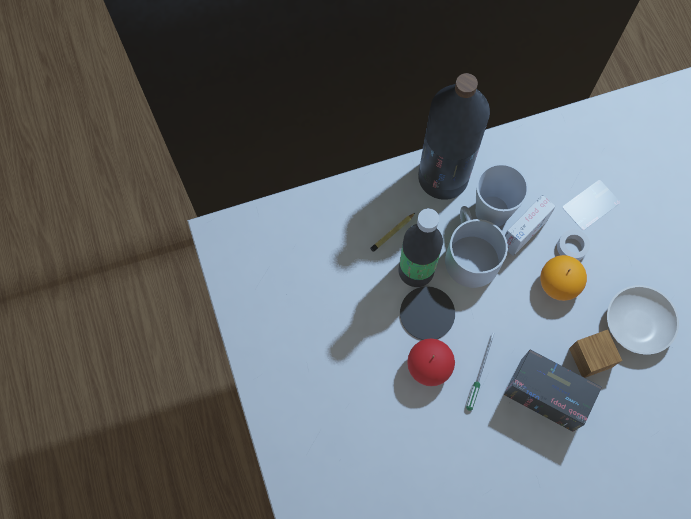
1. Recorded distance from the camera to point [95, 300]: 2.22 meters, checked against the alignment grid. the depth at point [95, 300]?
2.22 meters
